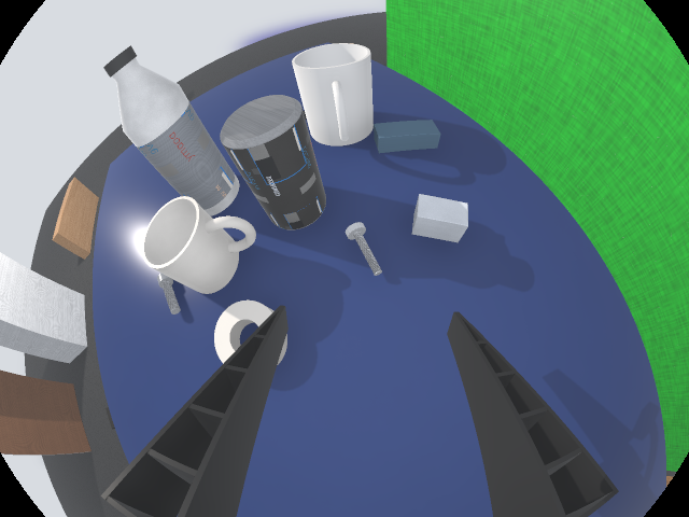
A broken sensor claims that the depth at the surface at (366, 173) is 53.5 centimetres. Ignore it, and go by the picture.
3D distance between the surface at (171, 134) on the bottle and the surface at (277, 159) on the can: 11.6 centimetres
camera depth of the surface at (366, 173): 27.2 centimetres
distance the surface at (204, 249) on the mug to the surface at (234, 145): 9.3 centimetres
